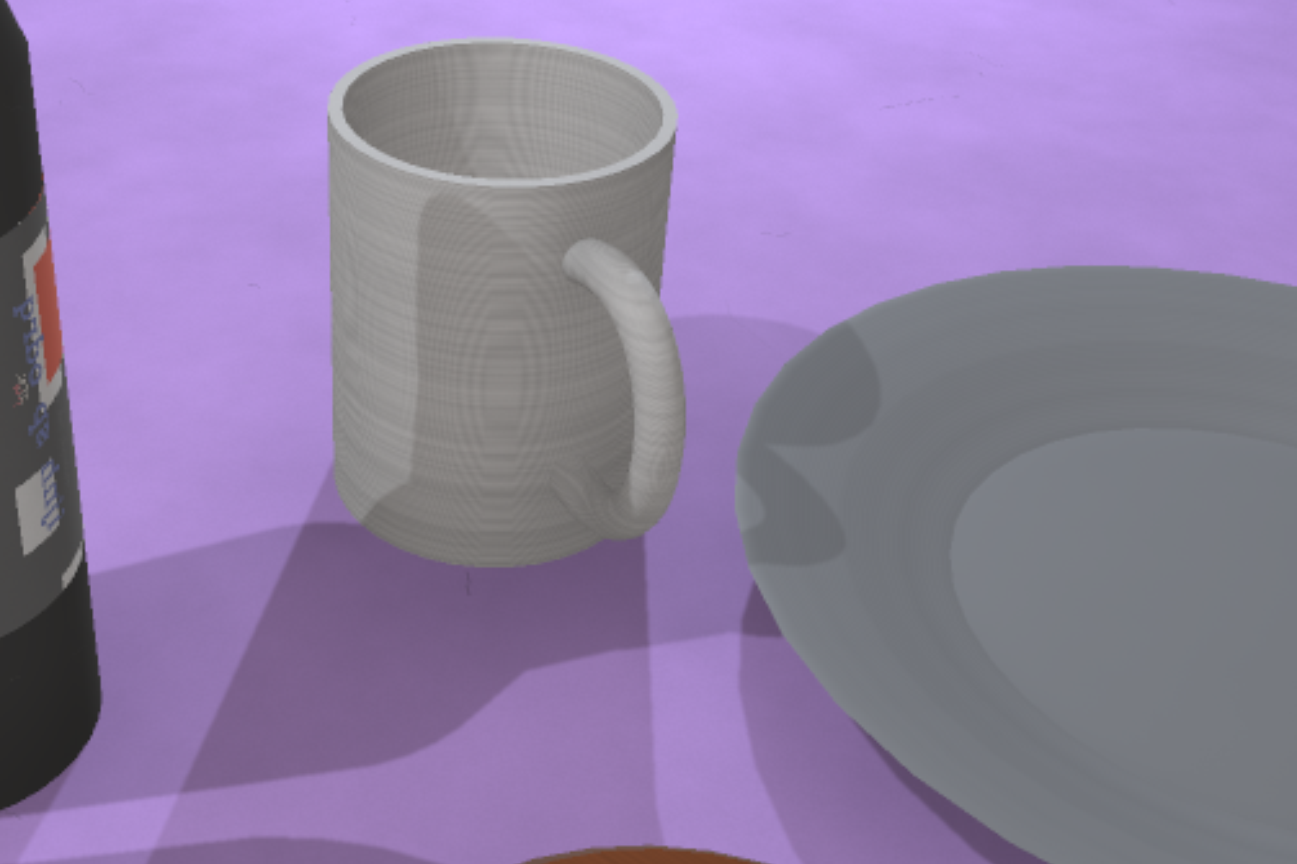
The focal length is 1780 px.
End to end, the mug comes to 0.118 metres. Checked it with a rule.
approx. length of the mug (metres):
0.118
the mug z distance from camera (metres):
0.357
